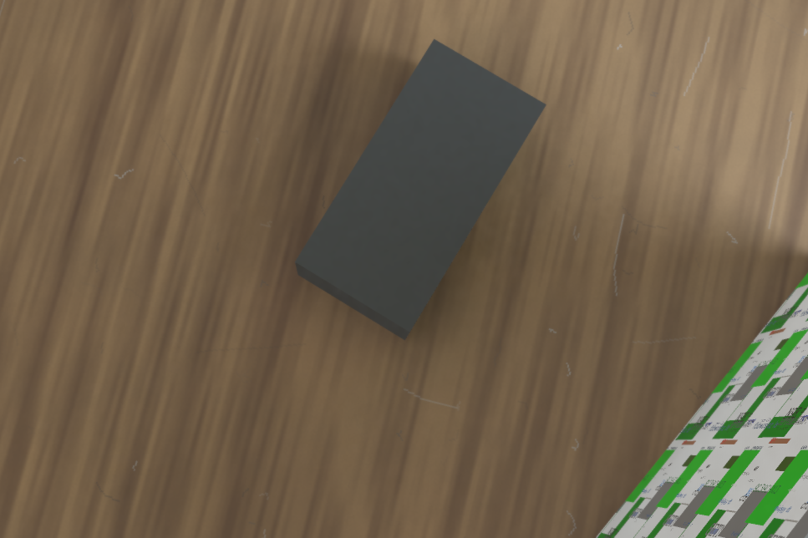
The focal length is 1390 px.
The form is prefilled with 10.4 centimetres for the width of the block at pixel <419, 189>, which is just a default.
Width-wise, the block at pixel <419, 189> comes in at 4.8 centimetres.
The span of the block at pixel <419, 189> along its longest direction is 10.1 centimetres.
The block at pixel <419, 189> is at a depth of 51.2 centimetres.
